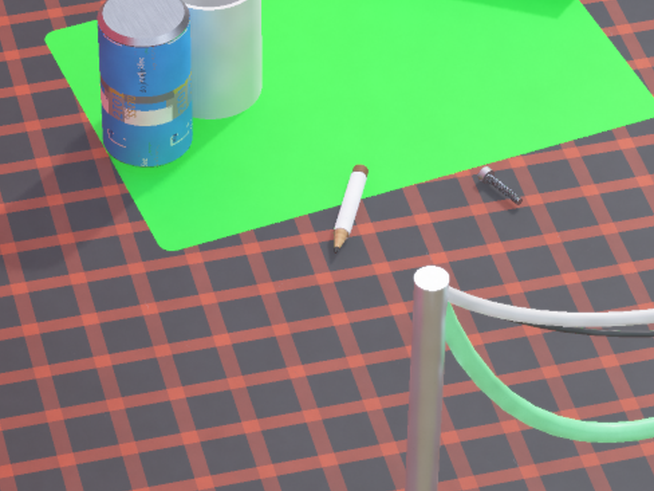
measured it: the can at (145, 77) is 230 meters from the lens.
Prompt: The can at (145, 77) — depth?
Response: About 2.2 meters, going by the photo. Is 230 meters a typo?

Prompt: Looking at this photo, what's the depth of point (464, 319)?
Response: 2.16 meters.

